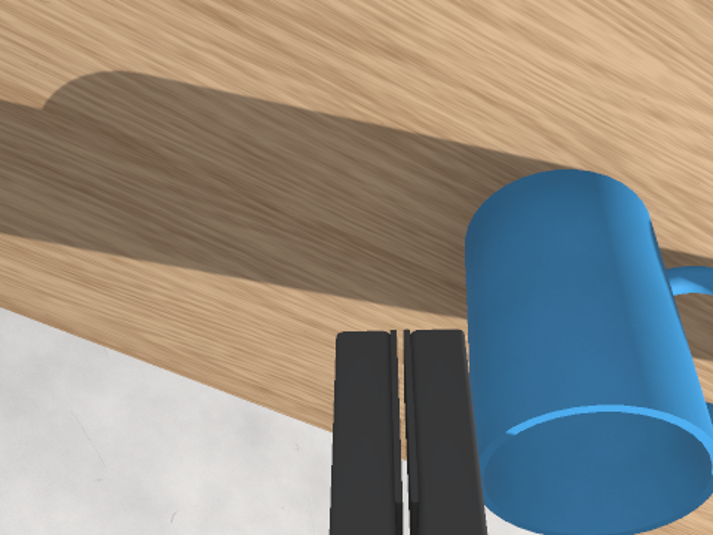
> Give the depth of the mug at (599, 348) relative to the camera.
23.5 cm.
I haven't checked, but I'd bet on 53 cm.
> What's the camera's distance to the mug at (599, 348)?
23.5 cm.
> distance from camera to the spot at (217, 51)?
27.5 cm.
